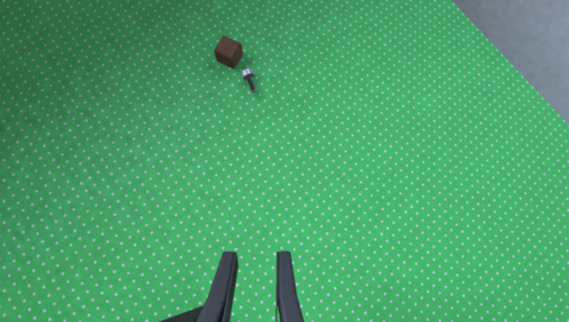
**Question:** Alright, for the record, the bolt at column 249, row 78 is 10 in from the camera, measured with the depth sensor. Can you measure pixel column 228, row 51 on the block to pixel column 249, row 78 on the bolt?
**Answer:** approx. 1.3 in

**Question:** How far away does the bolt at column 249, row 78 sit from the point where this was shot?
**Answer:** 10 in

